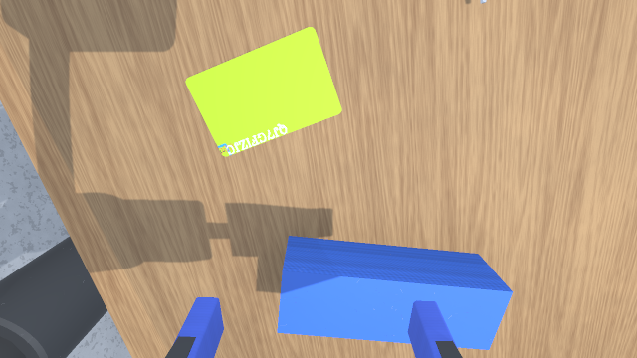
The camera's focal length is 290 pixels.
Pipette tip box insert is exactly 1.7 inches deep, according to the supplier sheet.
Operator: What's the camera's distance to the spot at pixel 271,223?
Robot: Estimated at 8.5 inches.
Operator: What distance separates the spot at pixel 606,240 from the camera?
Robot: I'd estimate 8.7 inches.
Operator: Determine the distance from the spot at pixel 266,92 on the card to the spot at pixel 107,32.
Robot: ~3.9 inches
